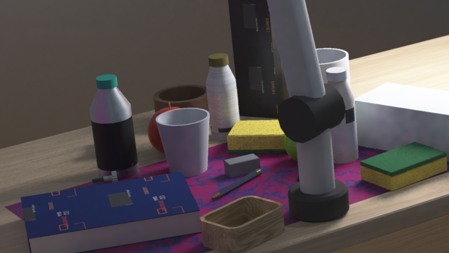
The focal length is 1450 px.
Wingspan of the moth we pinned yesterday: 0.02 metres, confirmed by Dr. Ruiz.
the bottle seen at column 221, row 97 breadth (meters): 0.05
